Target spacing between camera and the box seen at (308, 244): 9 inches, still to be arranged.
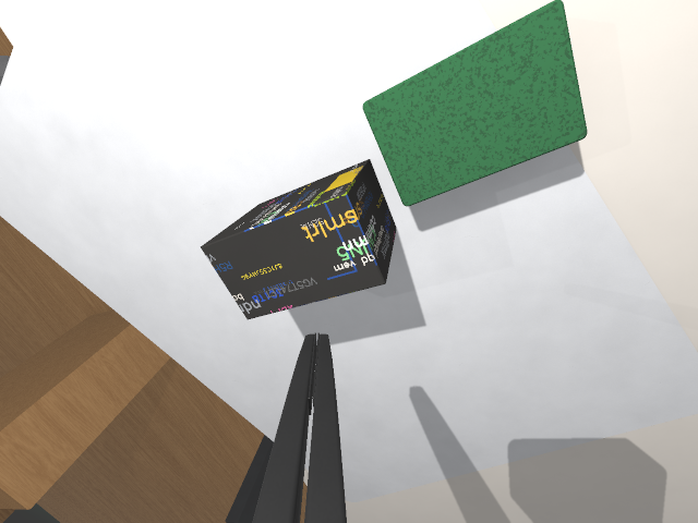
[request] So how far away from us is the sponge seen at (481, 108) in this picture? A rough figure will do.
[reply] about 7 inches
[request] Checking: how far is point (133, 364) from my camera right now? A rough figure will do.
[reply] about 55 inches
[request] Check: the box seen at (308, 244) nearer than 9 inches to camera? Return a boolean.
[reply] true
